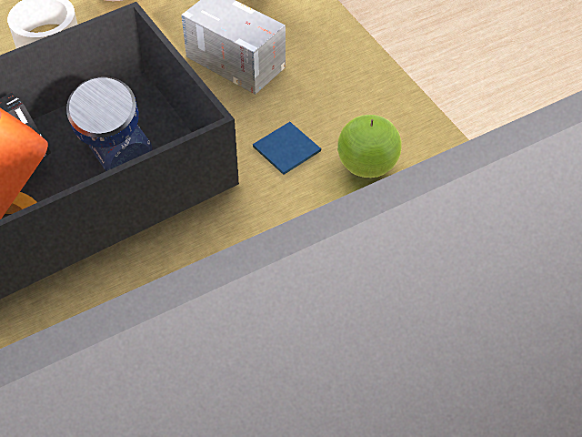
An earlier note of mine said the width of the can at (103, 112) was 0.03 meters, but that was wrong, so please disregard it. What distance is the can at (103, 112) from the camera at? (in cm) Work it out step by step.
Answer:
Actual size ≈ 8.2 cm
Opposite edges: (70, 122), (135, 101)
Size in pixels = sqrt((135 - 70)^2 + (122 - 101)^2) = 68 px
Focal length ≈ 890 px
Distance = focal length * actual size / size in pixels = 890 * 8.2 / 68 = 107.3 cm
